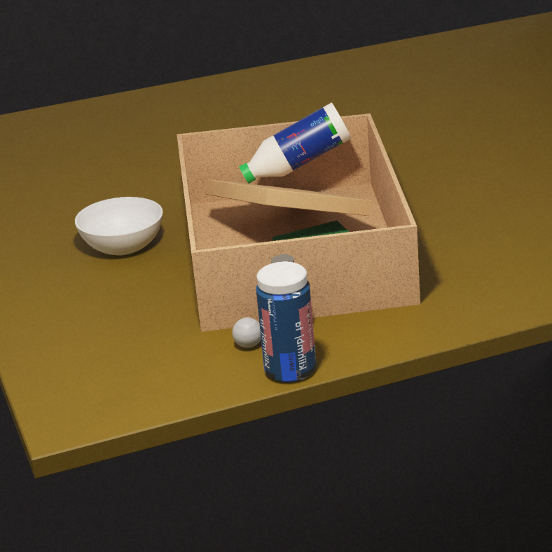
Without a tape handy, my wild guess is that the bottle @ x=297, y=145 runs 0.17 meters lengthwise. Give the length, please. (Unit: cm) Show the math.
Distance from the camera ≈ 232.4 cm
Edges: (243, 175), (341, 120)
Size in pixels = √((341 − 243)² + (175 − 120)²) = 112 px
Focal length ≈ 1550 px
Real size = distance from the camera × size in pixels ÷ focal length = 232.4 × 112 ÷ 1550 = 16.8 cm
